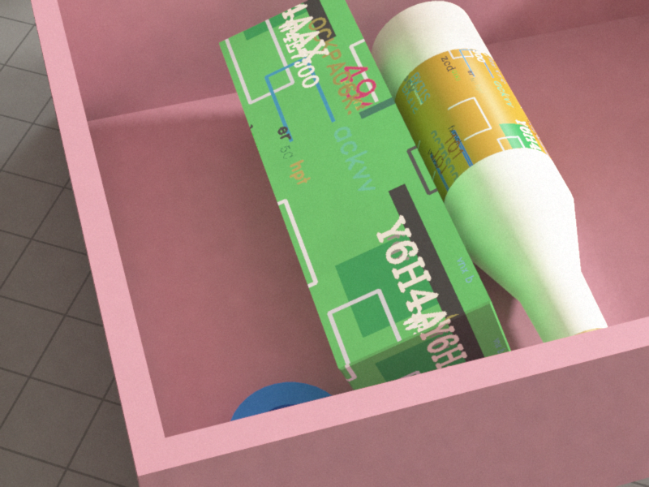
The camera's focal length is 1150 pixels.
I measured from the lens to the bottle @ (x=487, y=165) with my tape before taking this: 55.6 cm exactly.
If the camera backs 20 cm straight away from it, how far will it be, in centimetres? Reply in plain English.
That would be 75.6 cm.
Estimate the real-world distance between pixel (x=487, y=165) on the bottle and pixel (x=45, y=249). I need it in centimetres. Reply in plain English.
23 cm
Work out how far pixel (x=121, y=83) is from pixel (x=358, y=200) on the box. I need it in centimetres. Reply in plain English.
19.3 cm
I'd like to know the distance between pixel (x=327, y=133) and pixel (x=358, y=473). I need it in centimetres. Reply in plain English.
I get 17.2 cm.
